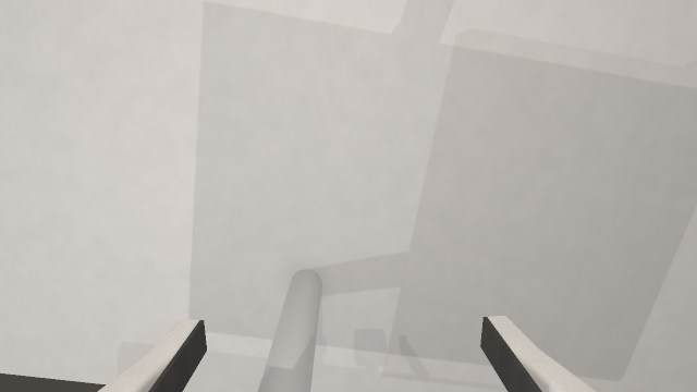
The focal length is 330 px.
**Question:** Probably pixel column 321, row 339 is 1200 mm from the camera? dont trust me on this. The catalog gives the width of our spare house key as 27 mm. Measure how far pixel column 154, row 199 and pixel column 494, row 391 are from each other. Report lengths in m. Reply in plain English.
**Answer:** The distance is about 1.162 m.

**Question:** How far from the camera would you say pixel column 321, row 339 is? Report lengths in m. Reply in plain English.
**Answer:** I'd say 0.987 m.

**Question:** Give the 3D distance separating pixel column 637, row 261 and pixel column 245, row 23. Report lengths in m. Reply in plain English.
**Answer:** 1.233 m

